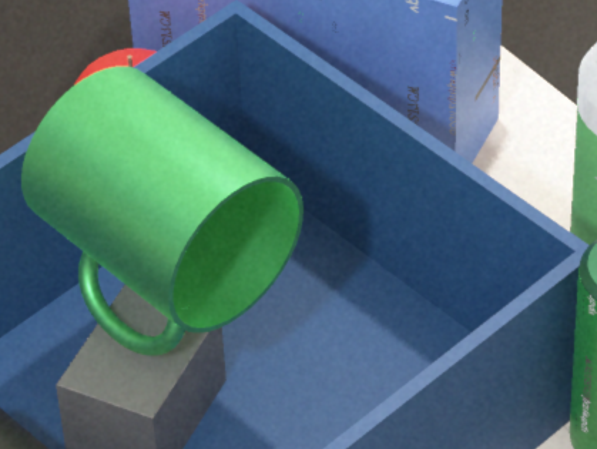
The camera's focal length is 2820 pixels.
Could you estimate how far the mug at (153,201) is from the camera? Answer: around 1.35 m
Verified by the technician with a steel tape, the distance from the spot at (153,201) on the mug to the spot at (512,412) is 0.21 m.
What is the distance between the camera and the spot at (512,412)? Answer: around 1.39 m
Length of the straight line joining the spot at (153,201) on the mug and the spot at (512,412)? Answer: 0.21 m
